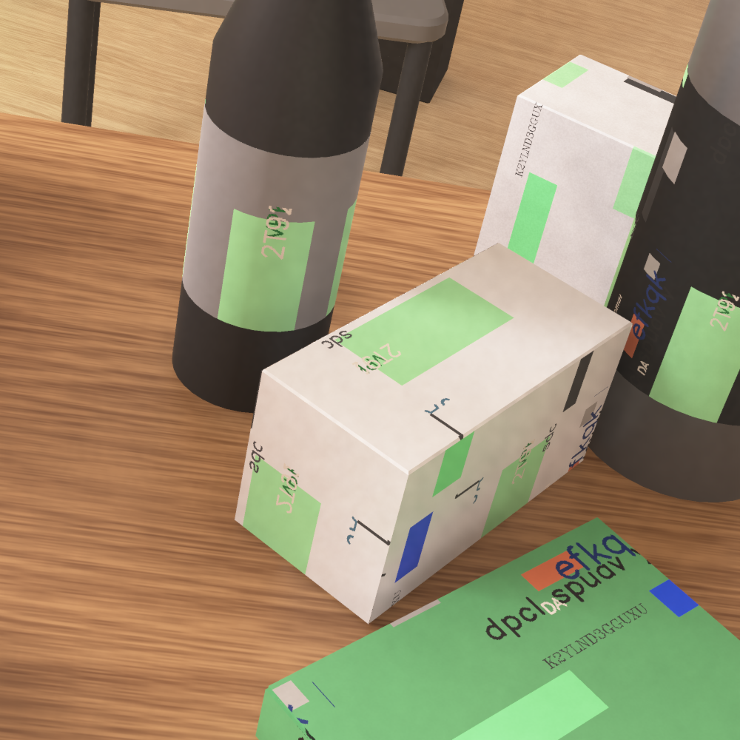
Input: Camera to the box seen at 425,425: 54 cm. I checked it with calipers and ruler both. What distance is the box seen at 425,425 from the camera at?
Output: 54 cm.
